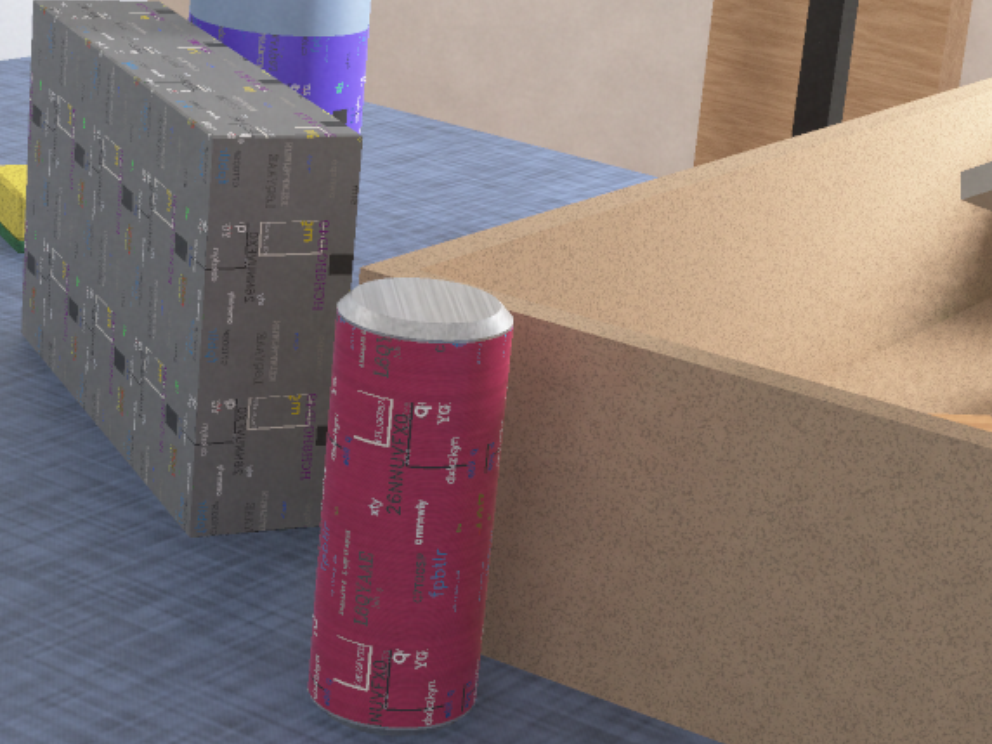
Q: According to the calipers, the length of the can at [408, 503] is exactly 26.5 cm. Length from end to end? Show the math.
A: Actual size = 26.5 cm (your figure)
So the length is 26.5 cm.
